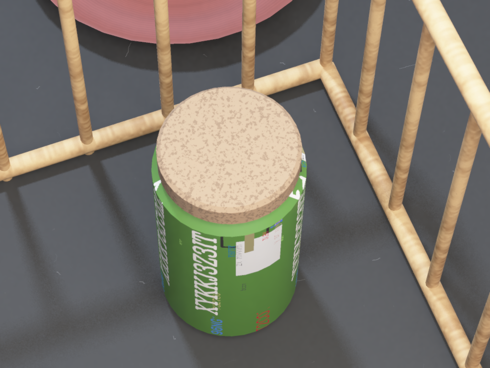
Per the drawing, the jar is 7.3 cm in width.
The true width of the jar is 7.3 cm.
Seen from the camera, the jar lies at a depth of 70 cm.
